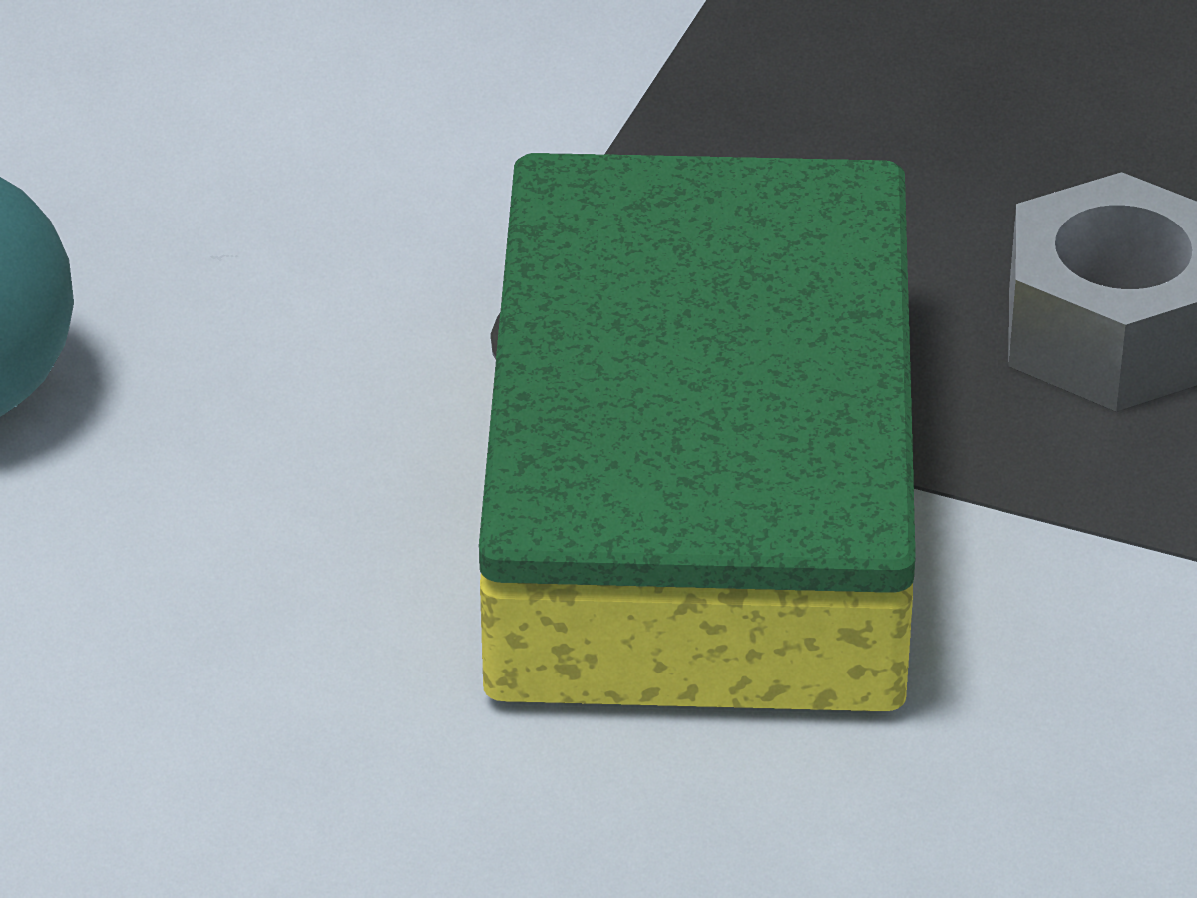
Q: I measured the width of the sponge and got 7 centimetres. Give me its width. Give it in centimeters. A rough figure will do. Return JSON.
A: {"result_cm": 7}
